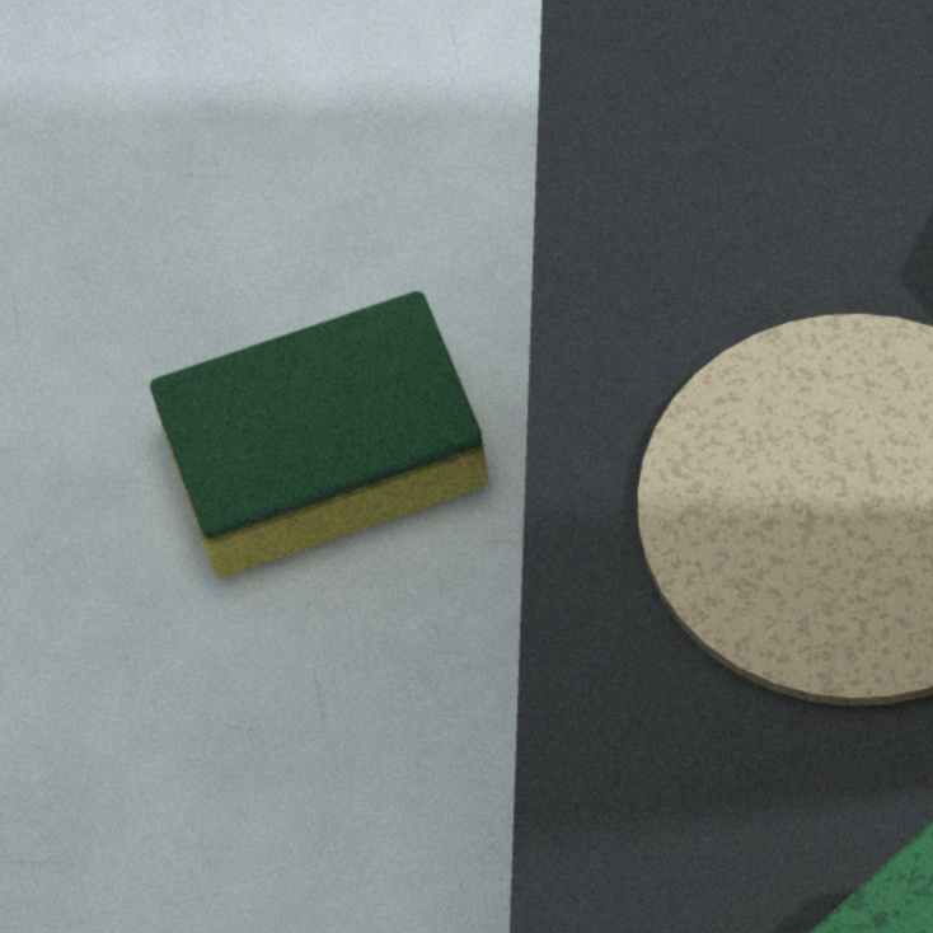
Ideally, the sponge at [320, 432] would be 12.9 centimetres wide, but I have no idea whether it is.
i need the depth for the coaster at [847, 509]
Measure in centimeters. 74.1 centimetres.
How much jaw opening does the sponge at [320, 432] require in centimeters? 8.8 centimetres.
